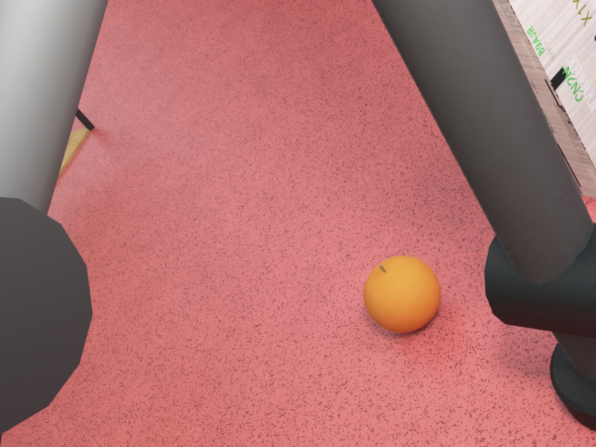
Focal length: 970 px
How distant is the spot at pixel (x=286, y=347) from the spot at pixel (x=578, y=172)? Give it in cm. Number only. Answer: 36.2
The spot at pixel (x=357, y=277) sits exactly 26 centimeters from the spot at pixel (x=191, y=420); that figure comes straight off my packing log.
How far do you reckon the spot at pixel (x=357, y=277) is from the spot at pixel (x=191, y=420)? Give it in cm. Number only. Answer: 26
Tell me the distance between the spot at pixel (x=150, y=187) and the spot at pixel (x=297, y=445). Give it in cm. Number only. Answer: 70.1
